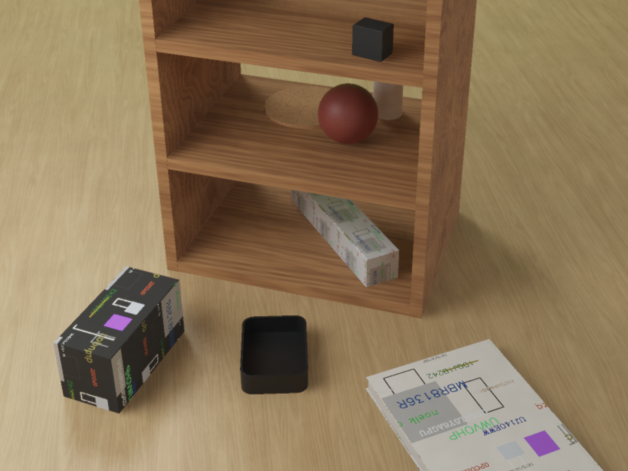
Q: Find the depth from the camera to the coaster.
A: Approx. 116.6 cm
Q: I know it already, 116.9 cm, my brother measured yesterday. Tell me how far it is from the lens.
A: 116.9 cm
